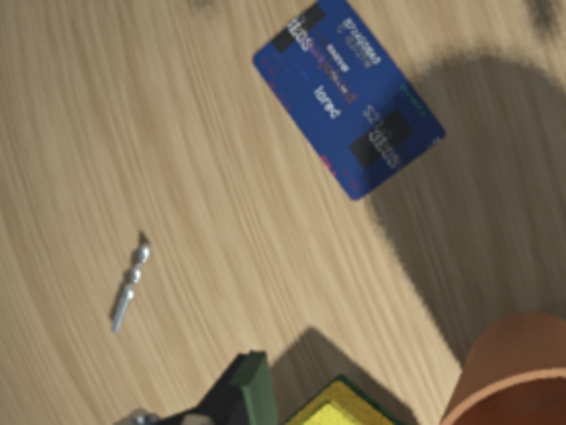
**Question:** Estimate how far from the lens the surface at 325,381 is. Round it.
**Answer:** ~10 inches

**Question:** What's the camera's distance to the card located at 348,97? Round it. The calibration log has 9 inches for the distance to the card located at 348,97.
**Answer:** 9 inches

